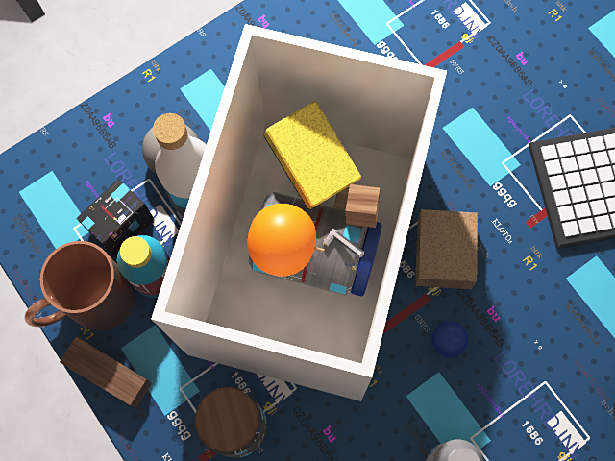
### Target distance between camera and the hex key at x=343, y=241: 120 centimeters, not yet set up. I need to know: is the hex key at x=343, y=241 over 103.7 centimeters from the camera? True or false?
false

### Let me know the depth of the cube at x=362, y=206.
roughly 88.5 centimeters

